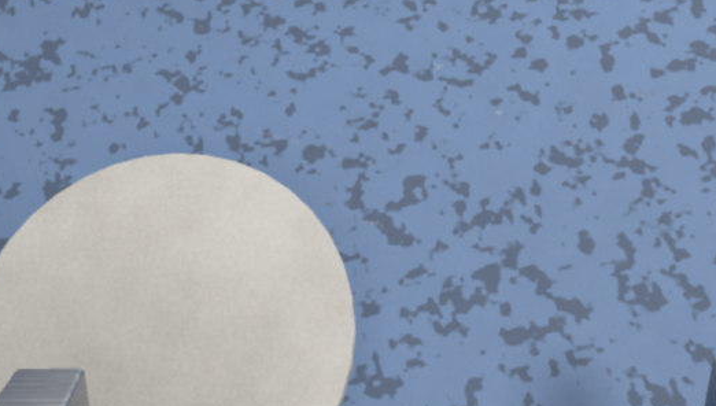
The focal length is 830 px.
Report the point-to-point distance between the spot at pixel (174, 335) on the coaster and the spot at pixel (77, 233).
3.6 cm.
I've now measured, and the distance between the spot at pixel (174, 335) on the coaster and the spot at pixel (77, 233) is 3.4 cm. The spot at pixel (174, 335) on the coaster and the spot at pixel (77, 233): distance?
3.4 cm.
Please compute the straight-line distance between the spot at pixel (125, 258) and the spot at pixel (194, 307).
2 cm.
